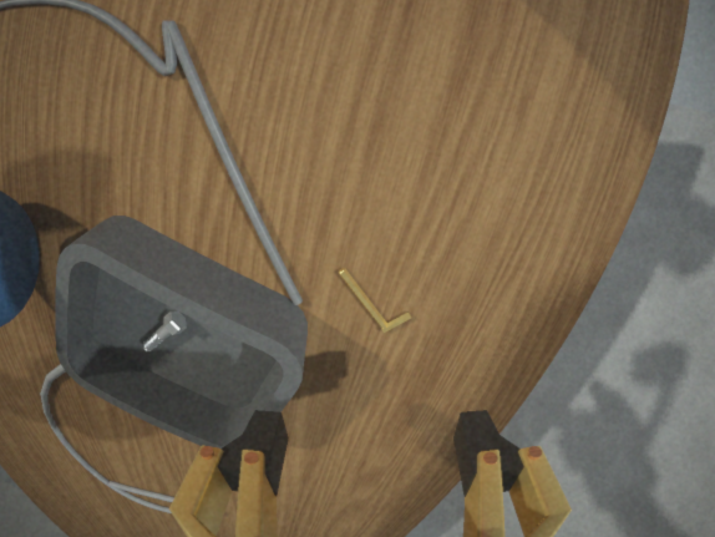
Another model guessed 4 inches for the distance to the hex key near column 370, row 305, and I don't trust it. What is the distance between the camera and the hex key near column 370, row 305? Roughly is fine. Approximately 6 inches
